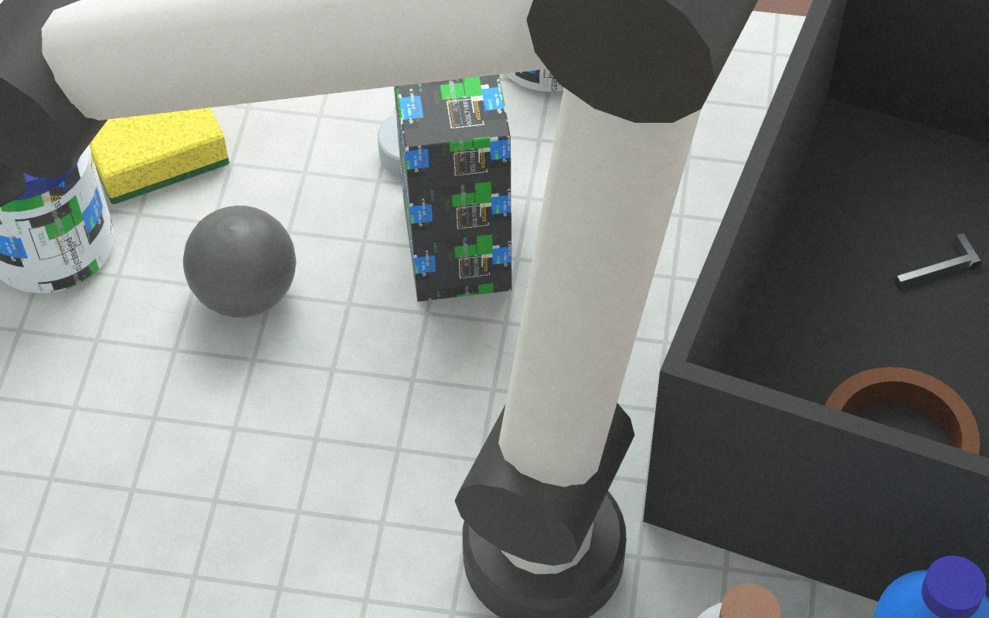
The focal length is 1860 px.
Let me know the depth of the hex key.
I'd say 123.3 cm.
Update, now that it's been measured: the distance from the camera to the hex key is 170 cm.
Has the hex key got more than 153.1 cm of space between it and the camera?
Yes
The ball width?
9.8 cm
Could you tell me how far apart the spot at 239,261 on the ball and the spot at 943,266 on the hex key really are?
I get 63.7 cm.
